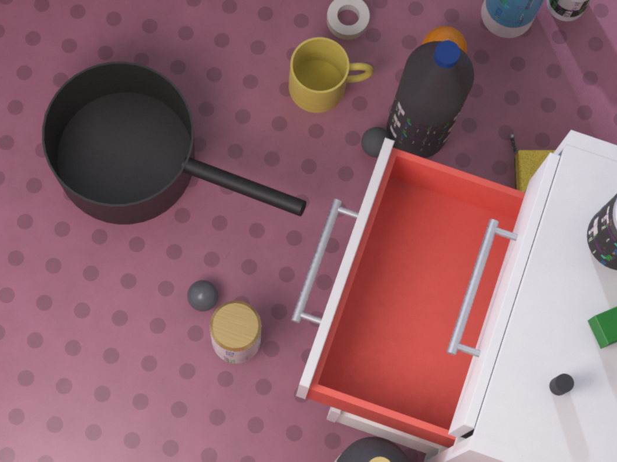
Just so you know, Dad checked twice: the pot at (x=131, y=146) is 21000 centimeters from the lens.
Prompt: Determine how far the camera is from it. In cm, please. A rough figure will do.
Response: About 196 centimeters, going by the photo. Is 21000 centimeters a typo?

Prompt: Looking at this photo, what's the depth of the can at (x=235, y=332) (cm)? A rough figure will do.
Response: 179 centimeters.

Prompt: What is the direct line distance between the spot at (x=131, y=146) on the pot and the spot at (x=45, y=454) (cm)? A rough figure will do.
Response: 44 centimeters.

